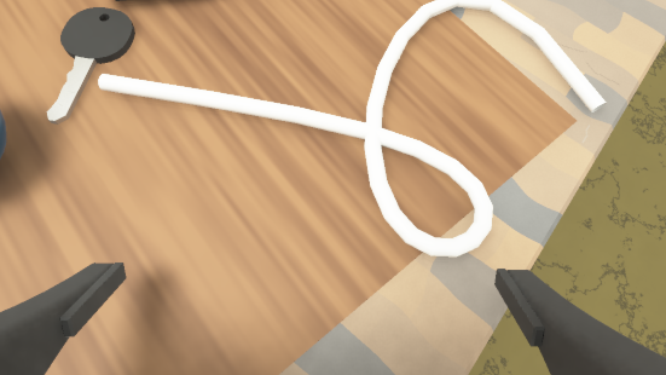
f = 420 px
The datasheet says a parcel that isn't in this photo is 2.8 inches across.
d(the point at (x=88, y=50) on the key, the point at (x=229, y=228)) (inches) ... 3.7
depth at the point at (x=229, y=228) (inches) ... 5.6
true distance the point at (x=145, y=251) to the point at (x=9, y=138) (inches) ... 2.7
